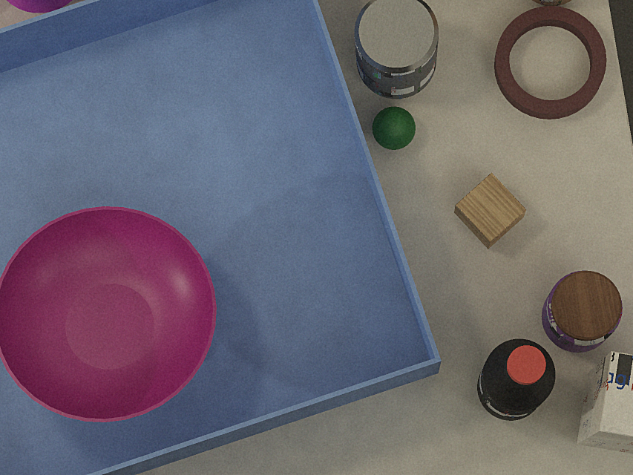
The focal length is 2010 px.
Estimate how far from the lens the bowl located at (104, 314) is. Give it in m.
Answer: 1.78m or so.
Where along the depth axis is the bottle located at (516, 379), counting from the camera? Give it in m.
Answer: Its depth is about 1.59m.
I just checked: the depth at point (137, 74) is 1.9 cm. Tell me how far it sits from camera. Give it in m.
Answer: That 1.9 cm doesn't fit this picture. I'd estimate 1.87m.
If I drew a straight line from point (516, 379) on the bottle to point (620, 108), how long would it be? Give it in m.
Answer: Looks like 0.37m.
